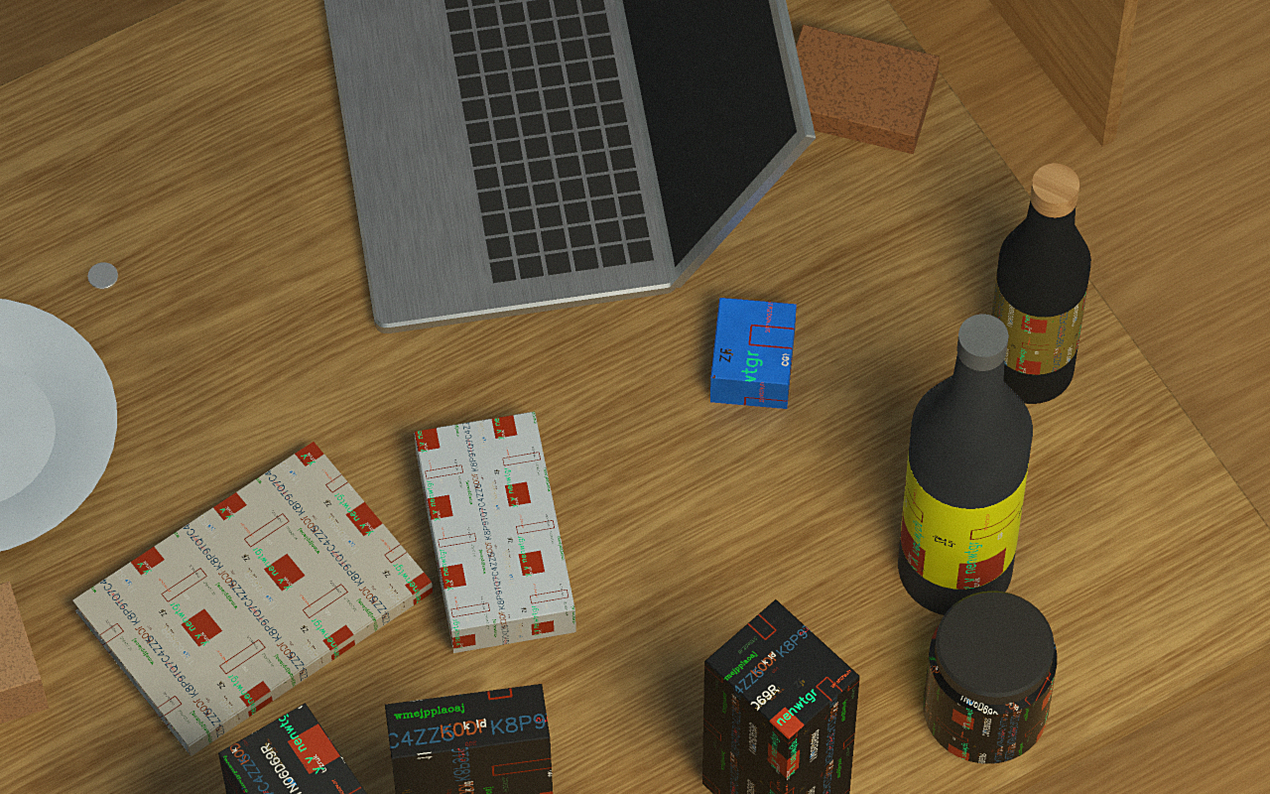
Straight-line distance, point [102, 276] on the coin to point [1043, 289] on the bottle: 0.65 meters.
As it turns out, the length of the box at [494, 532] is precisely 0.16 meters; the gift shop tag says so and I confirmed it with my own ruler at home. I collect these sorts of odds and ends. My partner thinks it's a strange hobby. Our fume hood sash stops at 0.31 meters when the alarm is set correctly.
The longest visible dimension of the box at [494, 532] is 0.16 meters.
